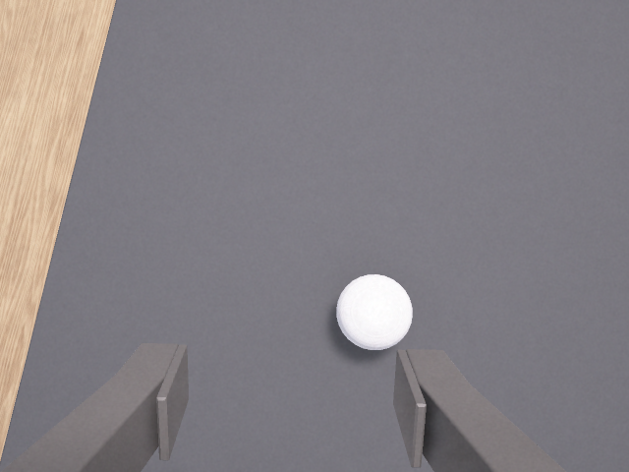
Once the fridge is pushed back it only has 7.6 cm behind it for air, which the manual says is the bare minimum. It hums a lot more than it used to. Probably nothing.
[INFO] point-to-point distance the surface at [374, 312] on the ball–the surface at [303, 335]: 8 cm.
